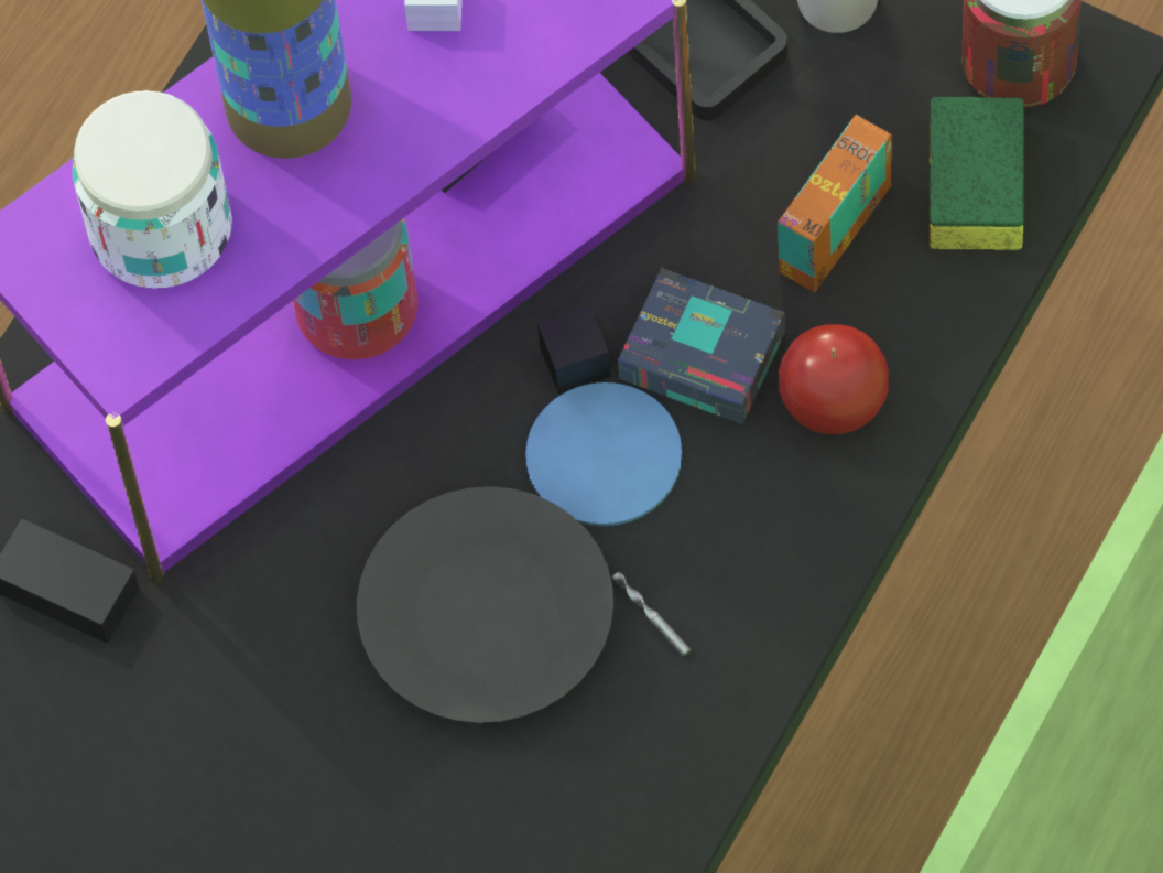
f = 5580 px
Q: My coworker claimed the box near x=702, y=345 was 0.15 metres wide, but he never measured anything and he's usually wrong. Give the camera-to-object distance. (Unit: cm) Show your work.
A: Actual span ~ 8.8 cm
Opposite edges: (636, 321), (766, 369)
Apparent span = sqrt((766 - 636)**2 + (369 - 321)**2) = 139 px
Distance from the camera = focal length * actual span / apparent span = 5580 * 8.8 / 139 = 353.3 cm
